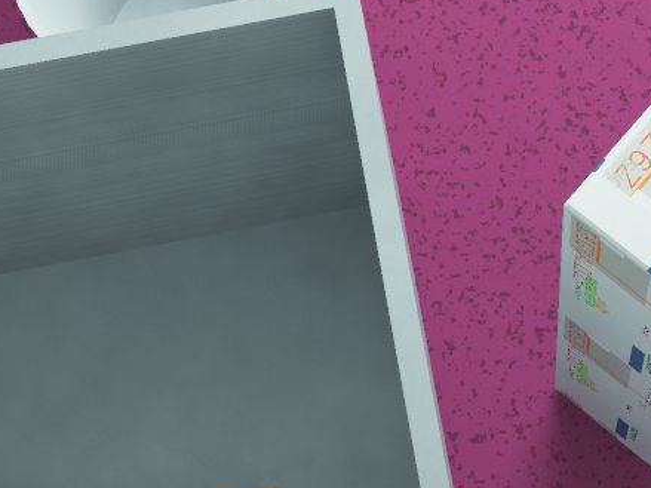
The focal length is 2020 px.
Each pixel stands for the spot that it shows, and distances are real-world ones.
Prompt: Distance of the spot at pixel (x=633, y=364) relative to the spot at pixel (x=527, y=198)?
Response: 139 millimeters.

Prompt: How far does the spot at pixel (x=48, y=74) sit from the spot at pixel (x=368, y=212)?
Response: 174 millimeters.

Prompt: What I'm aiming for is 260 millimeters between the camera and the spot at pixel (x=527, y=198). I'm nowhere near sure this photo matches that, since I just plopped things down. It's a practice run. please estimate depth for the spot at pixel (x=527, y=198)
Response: 681 millimeters.

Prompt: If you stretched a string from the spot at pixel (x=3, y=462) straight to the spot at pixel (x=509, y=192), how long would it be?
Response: 190 millimeters.

